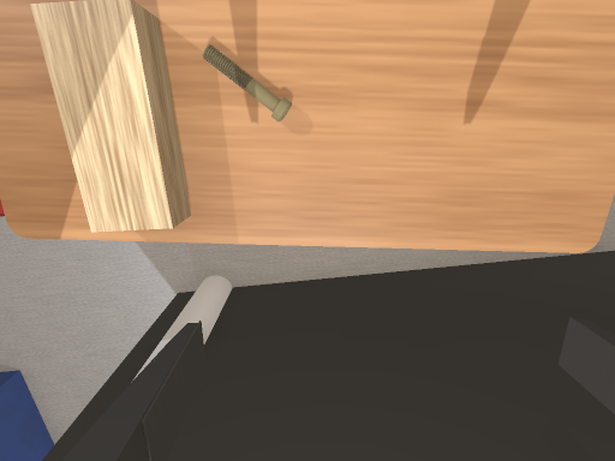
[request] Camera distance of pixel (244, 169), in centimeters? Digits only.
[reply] 18.5
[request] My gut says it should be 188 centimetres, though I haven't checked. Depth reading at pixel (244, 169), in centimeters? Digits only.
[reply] 18.5
